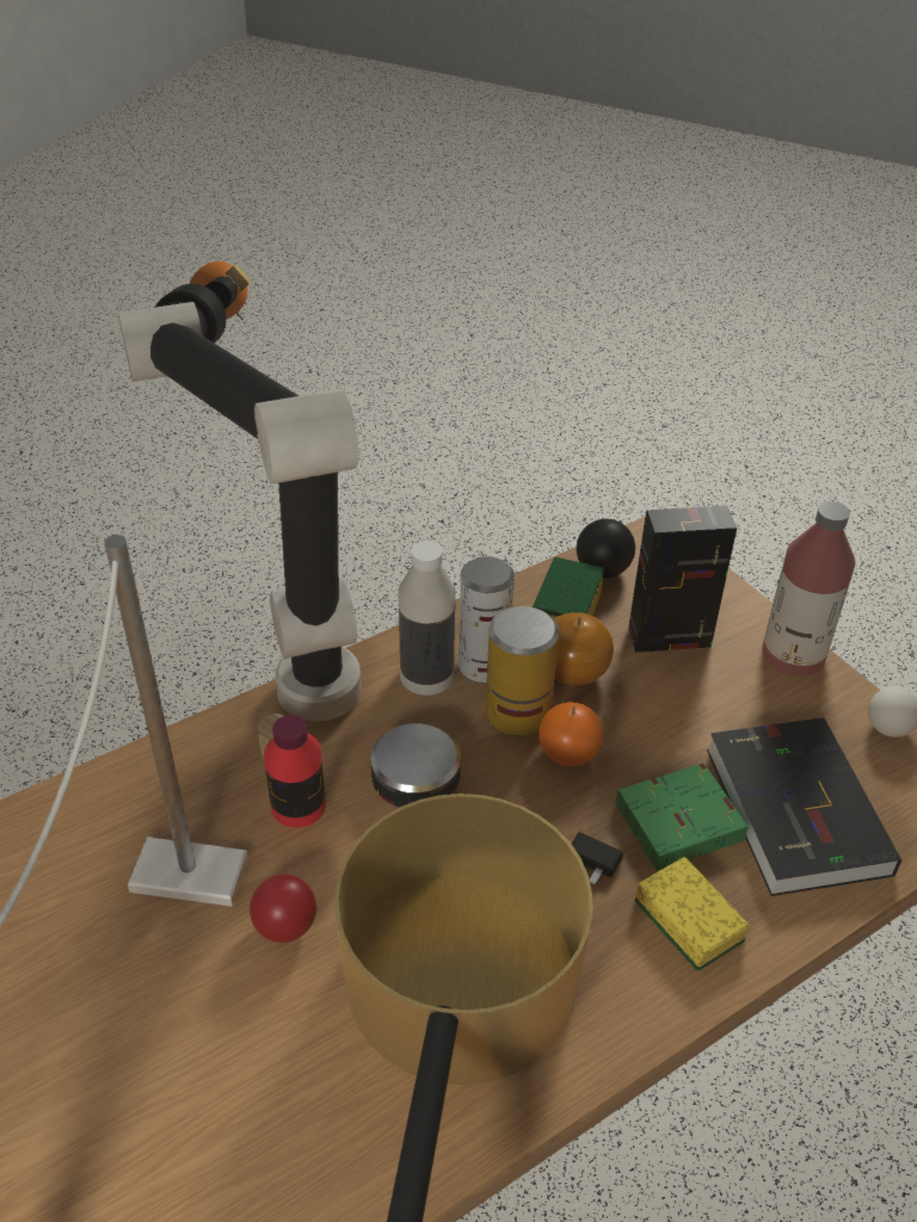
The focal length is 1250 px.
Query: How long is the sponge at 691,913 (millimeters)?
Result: 87
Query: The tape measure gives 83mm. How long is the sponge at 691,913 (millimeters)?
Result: 83
